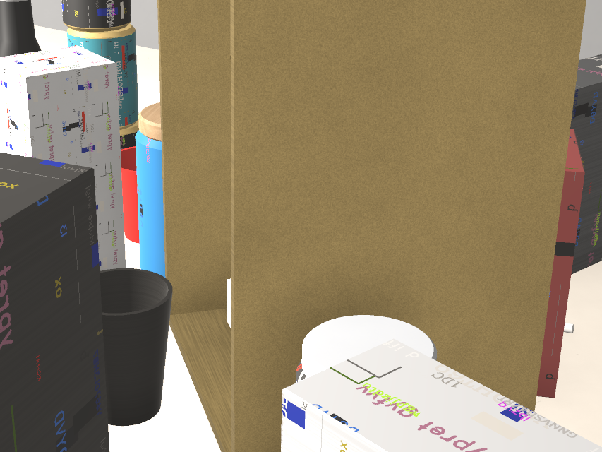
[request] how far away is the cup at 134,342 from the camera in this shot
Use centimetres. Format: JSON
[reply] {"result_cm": 72.7}
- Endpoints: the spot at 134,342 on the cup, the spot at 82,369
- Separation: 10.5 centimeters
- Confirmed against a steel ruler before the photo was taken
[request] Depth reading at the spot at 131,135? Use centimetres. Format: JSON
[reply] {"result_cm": 120.2}
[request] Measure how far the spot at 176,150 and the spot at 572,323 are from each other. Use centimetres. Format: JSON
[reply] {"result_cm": 34.4}
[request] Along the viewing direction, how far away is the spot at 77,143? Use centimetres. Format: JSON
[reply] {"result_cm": 85.8}
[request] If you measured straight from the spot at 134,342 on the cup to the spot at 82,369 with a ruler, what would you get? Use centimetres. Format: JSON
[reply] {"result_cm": 10.5}
